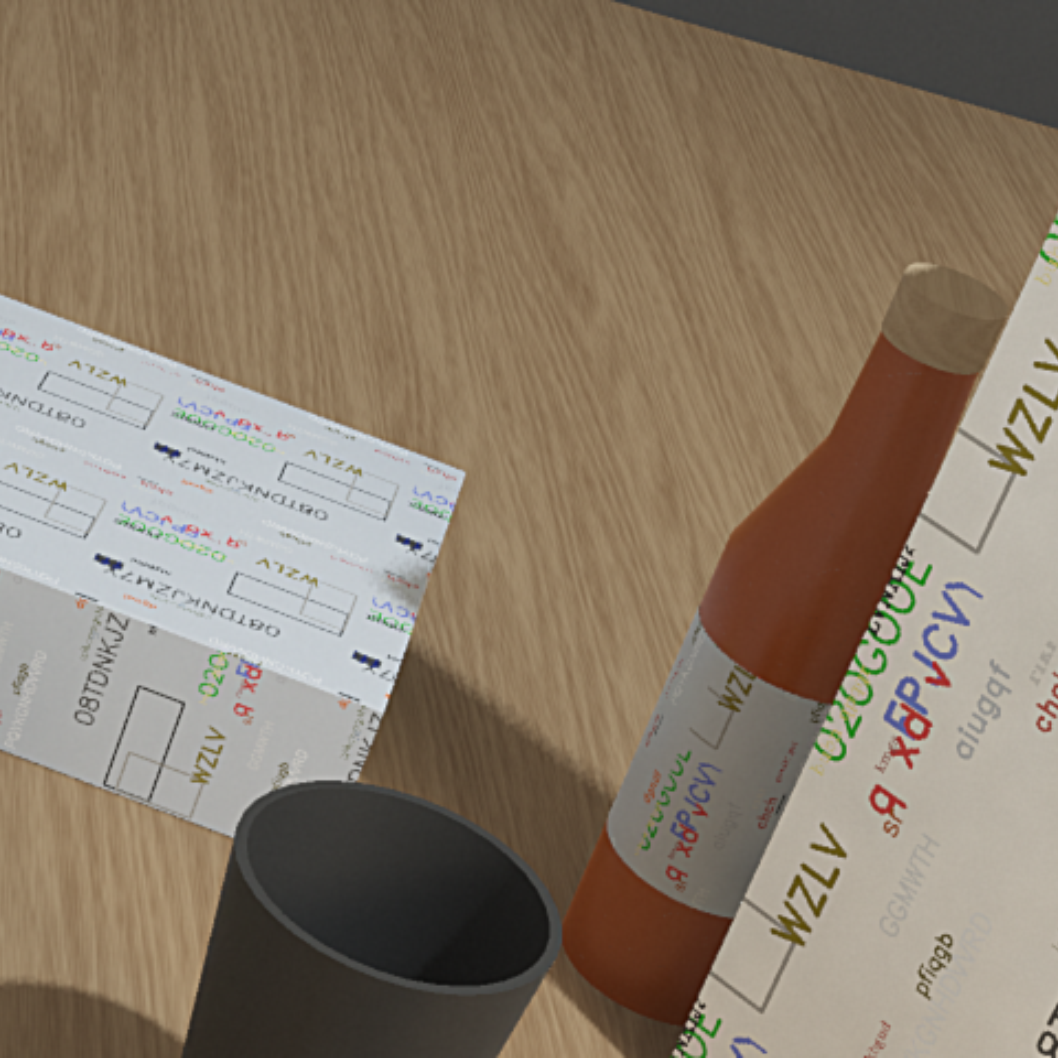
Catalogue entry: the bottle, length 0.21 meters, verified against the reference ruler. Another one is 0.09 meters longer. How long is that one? 0.3 meters
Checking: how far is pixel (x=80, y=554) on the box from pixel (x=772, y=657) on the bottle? 0.183 meters
